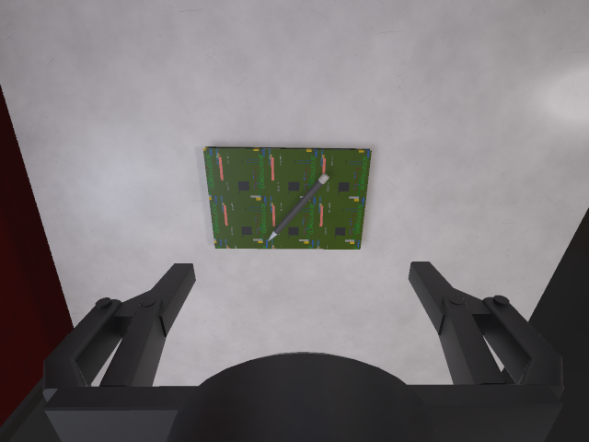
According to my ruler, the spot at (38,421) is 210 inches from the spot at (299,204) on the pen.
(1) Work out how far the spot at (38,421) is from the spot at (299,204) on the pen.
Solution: From what you told me, 210 inches.
